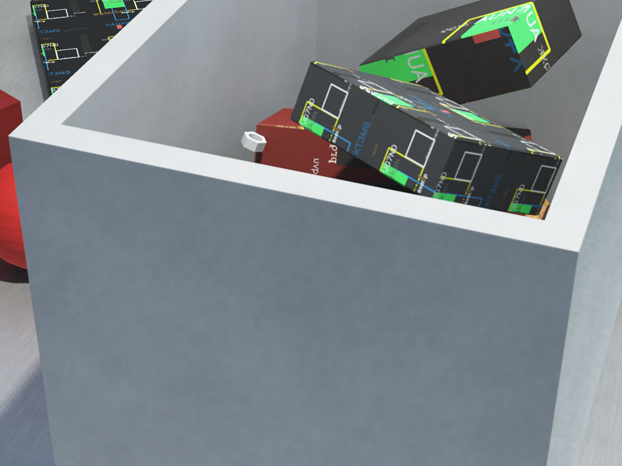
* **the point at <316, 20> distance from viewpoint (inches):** 28.8
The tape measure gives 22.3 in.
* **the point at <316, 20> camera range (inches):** 22.3
